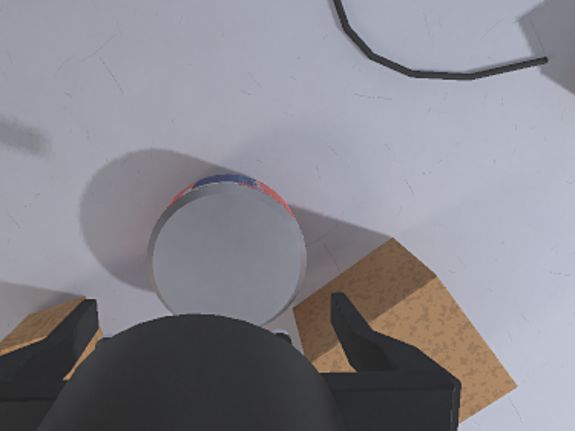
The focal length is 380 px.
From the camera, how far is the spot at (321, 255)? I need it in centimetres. 24.1 centimeters
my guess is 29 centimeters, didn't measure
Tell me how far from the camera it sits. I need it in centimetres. 24.1 centimeters
